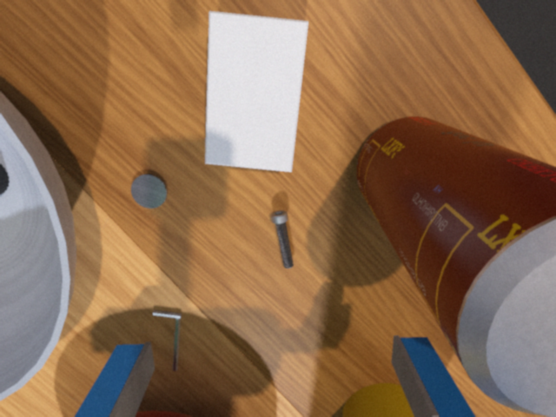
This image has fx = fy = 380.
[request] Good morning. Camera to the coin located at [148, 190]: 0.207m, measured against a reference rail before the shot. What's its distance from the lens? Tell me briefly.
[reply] The distance from the camera to the coin located at [148, 190] is 0.207m.
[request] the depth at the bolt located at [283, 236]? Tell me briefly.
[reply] Along the camera's viewing axis, the bolt located at [283, 236] is 0.21m out.
